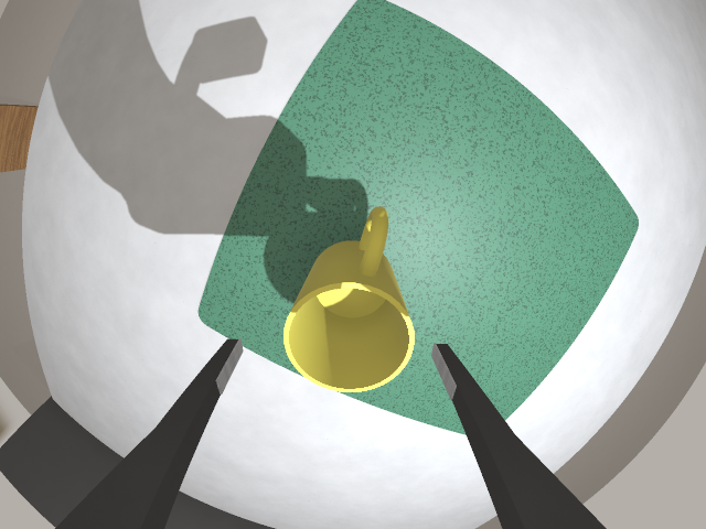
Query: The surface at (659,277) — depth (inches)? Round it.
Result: 10 inches.
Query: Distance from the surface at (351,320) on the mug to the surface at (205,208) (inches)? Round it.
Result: 7 inches.
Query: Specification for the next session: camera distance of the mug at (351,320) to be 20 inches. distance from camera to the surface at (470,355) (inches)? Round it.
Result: 11 inches.
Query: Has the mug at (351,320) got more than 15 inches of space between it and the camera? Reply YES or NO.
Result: NO.
